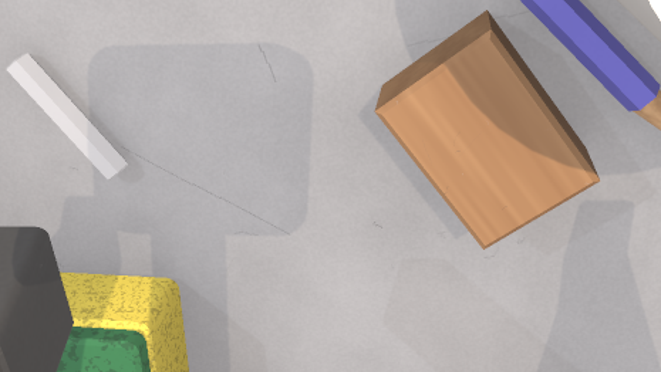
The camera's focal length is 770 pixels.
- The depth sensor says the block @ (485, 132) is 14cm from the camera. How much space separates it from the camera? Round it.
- 14cm.
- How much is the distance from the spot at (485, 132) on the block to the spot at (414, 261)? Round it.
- 5cm.
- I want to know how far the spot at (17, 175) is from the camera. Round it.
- 18cm.
